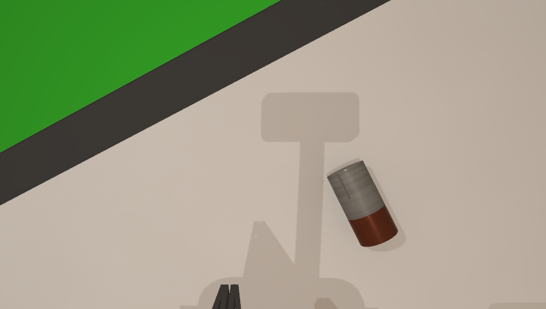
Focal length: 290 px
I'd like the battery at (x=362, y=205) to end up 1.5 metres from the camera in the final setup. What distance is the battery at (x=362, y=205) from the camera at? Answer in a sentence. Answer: The camera sees the battery at (x=362, y=205) at a depth of 0.179 metres.
